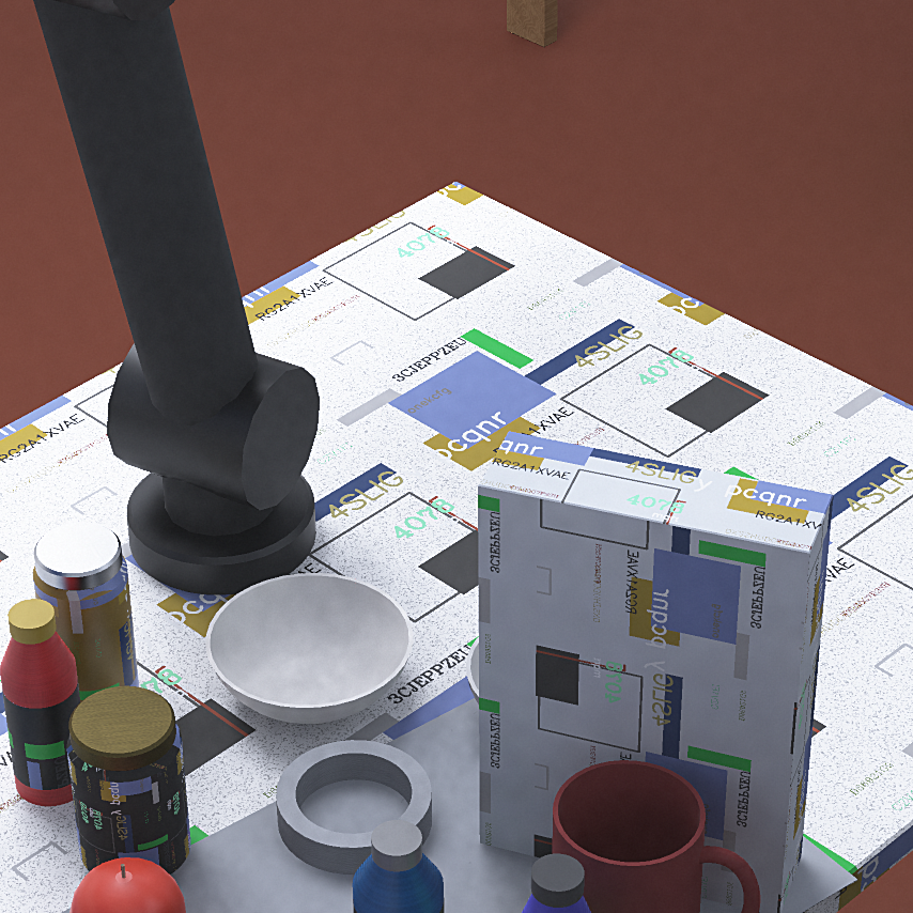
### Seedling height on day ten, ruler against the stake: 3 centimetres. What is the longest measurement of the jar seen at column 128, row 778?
Around 11 centimetres.

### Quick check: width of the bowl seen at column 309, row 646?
Around 14 centimetres.

